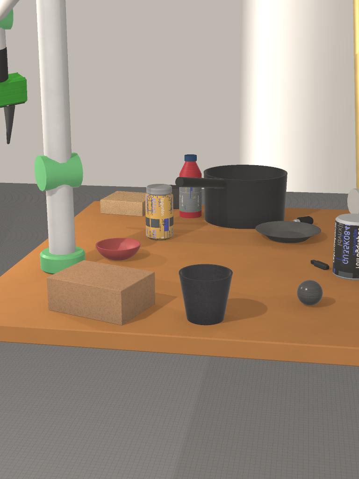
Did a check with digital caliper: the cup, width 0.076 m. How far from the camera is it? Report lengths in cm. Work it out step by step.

True span = 7.6 cm, as given
Edges: (183, 294), (228, 294)
Apparent span = 228 - 183 = 45 px
Focal length ≈ 730 px
Depth = focal length * true span / apparent span = 730 * 7.6 / 45 = 123.3 cm
